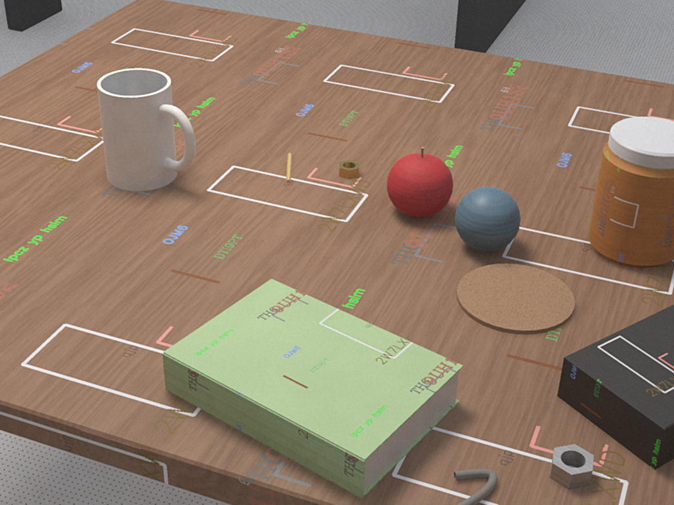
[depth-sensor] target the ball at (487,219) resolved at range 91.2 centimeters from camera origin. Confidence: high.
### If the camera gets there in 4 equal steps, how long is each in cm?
That would be 22.8 centimeters.

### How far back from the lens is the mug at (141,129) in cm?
Relative to the camera, the mug at (141,129) sits at a depth of 99.5 centimeters.

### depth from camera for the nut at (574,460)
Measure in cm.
Along the camera's viewing axis, the nut at (574,460) is 71.4 centimeters out.

